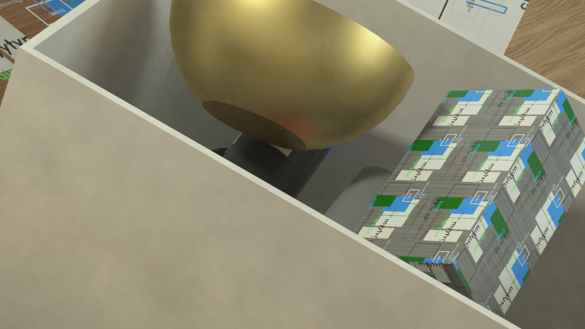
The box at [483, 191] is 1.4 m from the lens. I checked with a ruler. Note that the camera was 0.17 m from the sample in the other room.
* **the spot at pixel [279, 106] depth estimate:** 1.44 m
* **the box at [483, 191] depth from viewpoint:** 1.4 m
